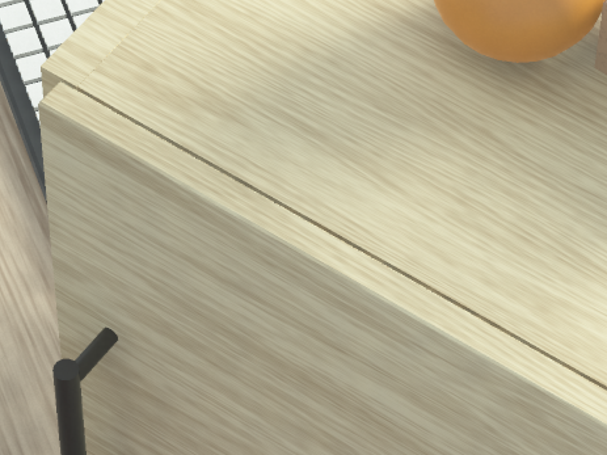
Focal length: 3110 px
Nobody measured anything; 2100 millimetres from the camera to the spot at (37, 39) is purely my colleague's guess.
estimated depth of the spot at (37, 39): 1684 millimetres
